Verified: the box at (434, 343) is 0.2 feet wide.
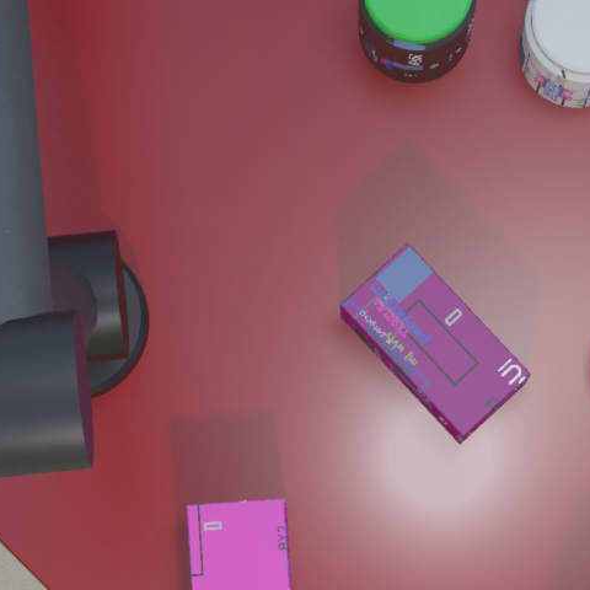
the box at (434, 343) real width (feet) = 0.2
